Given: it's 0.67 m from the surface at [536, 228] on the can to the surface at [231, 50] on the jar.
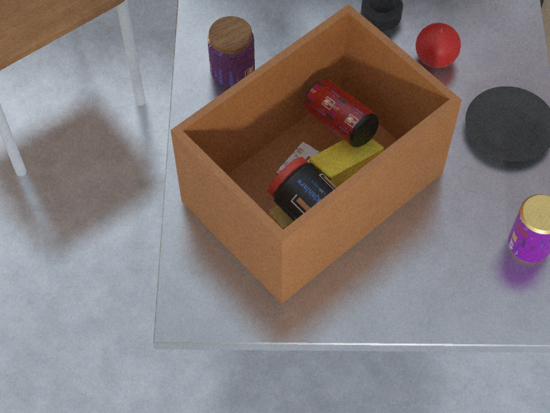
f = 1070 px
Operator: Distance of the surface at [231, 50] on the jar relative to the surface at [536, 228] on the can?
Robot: 0.67 m
